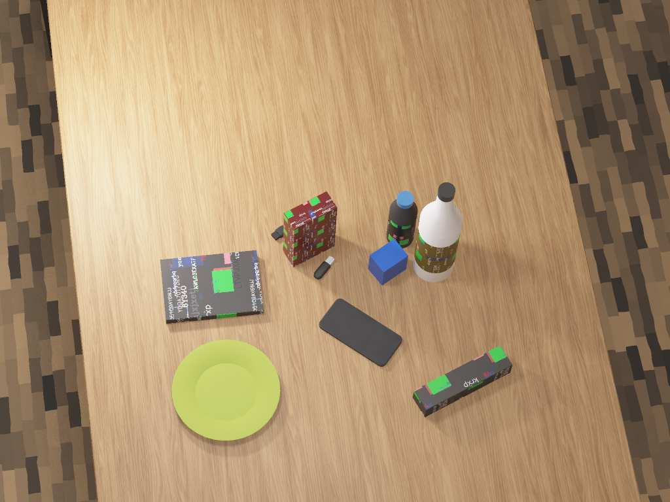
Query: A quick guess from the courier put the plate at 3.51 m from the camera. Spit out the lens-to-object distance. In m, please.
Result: 3.47 m.
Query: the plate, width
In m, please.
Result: 0.19 m.
